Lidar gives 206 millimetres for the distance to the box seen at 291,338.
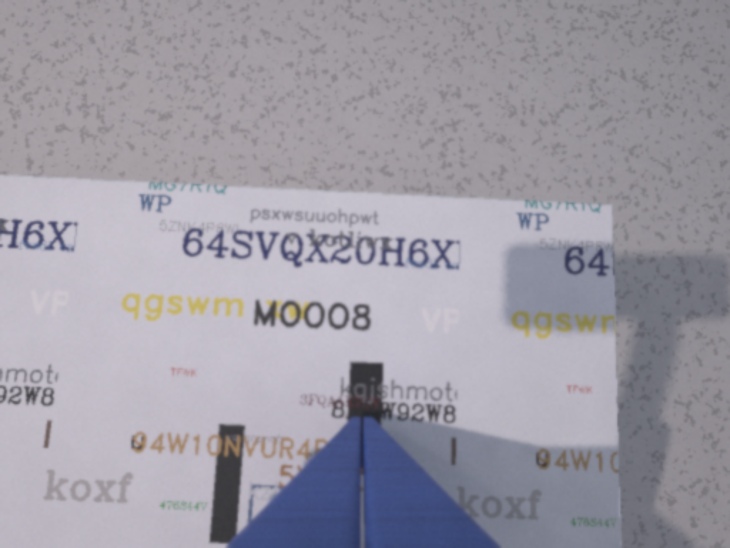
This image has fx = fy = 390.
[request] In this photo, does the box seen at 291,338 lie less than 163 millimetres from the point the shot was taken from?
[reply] No
